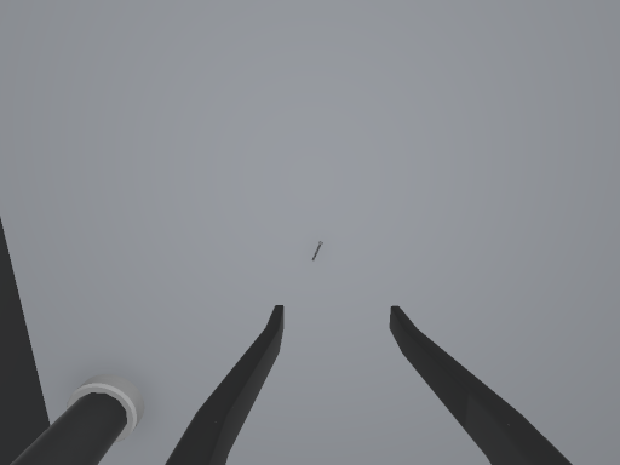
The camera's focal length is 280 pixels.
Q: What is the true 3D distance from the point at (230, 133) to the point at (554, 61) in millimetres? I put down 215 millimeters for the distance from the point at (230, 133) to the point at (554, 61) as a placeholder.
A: ~354 millimeters
